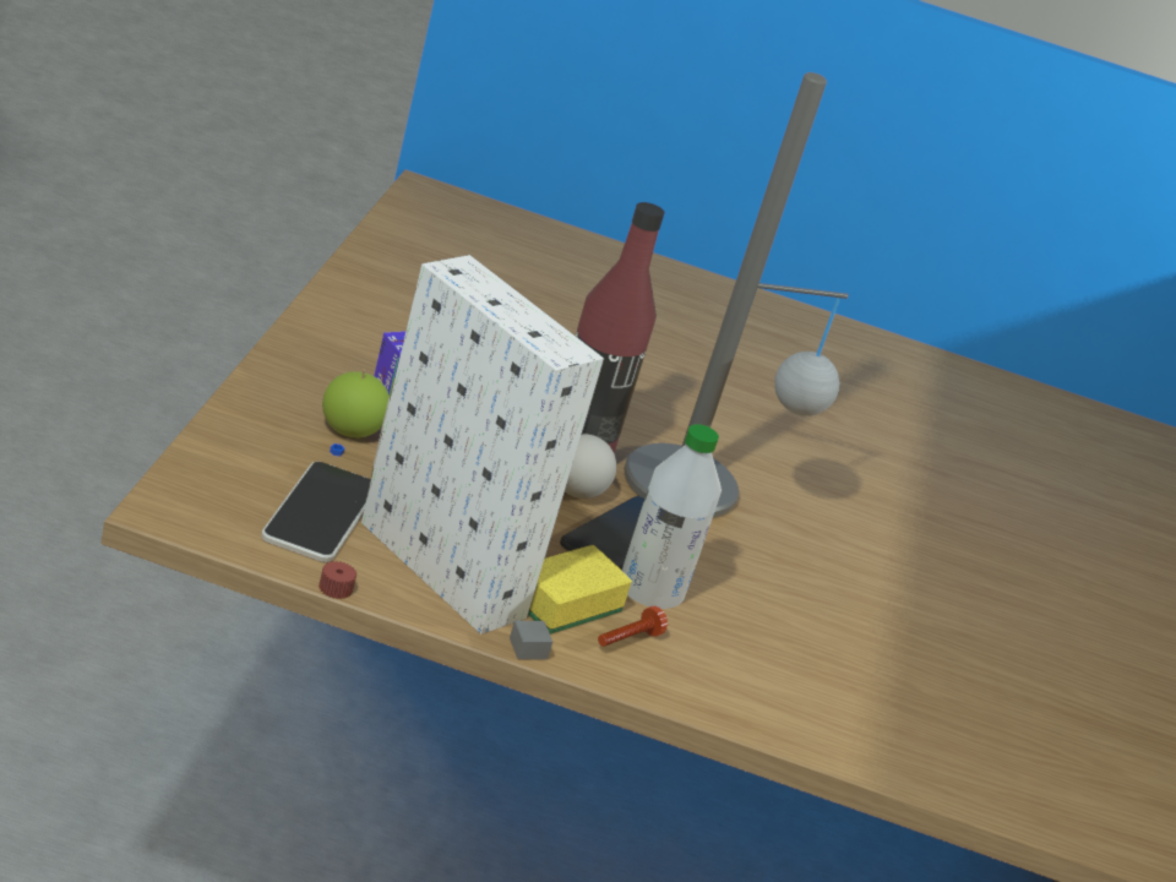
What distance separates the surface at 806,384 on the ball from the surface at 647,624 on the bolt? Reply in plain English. From the surface at 806,384 on the ball to the surface at 647,624 on the bolt it is 31cm.
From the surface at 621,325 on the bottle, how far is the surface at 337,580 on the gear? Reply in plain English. Measured in 3D, the distance from the surface at 621,325 on the bottle to the surface at 337,580 on the gear is 41cm.
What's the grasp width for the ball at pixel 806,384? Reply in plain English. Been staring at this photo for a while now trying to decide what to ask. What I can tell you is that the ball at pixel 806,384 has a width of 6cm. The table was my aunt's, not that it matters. The ball at pixel 806,384 has a width of 6cm.
